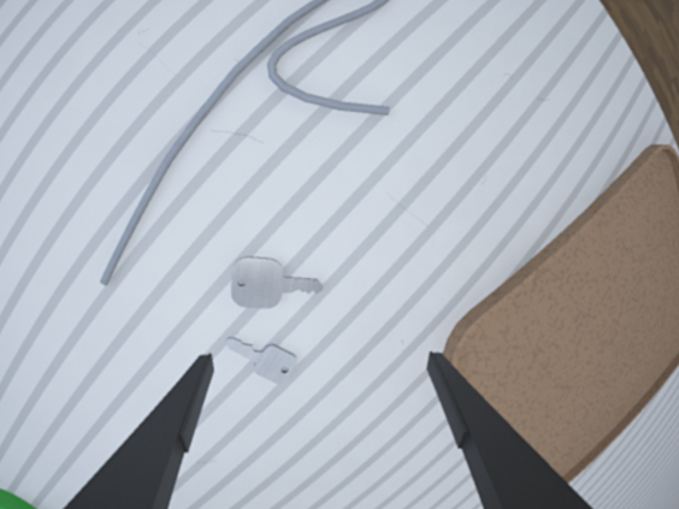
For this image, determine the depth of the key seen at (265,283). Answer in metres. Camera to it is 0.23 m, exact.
0.23 m from the camera.
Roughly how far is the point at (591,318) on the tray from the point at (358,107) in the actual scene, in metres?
It comes to 0.267 m.
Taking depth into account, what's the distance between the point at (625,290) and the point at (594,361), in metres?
It comes to 0.072 m.
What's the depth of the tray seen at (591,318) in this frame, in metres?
It's 0.299 m away.
